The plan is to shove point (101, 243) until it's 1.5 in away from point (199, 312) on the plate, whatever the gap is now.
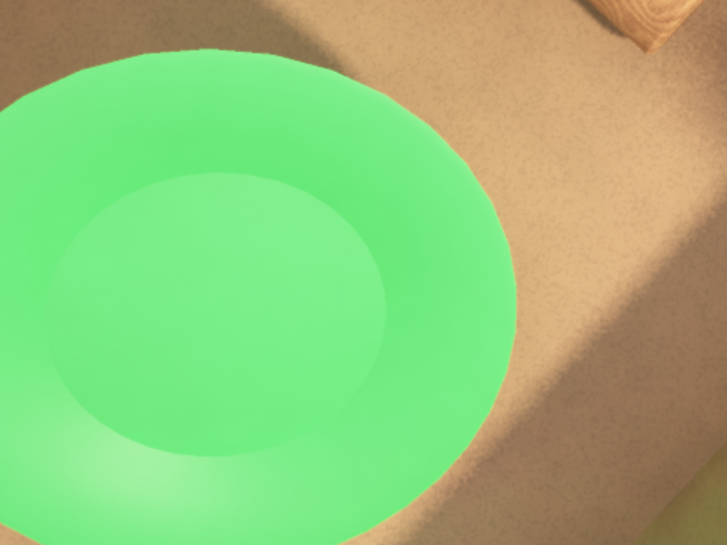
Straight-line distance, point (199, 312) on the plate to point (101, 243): 1.3 in.
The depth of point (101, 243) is 10.8 in.
